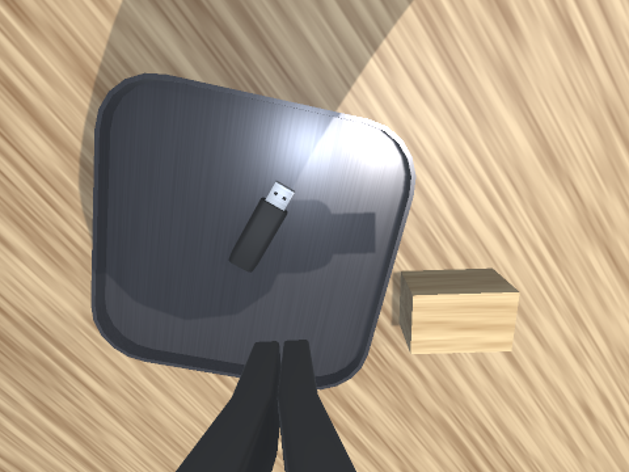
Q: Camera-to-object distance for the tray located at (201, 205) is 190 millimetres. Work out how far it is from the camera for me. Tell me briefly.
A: 190 millimetres.
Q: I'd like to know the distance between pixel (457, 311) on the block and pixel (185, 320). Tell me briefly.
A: Straight line: 153 millimetres.
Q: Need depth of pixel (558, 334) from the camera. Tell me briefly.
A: The depth is 213 millimetres.
